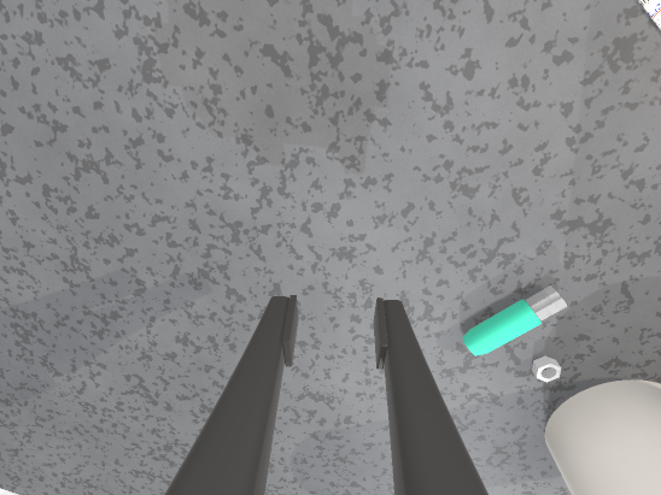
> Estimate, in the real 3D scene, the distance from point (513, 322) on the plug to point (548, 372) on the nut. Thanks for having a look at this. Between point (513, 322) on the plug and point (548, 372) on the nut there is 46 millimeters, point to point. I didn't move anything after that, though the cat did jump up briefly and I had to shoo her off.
Straight line: 46 millimeters.
